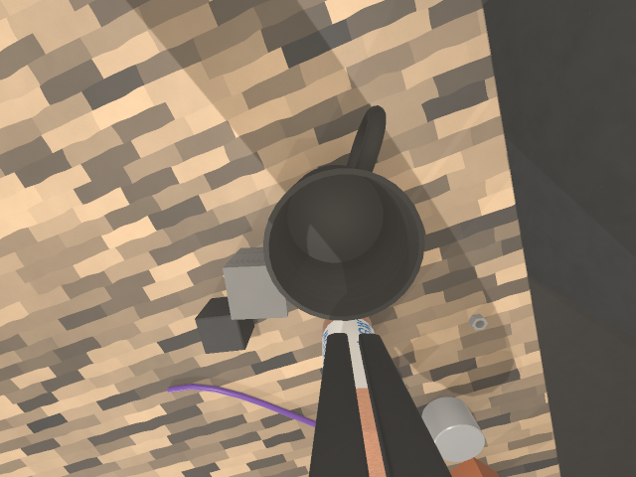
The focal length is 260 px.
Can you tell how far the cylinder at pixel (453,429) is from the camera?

9.8 inches

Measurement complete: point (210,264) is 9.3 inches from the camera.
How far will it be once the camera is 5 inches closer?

4.3 inches

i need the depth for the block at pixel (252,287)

7.6 inches

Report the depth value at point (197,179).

8.4 inches

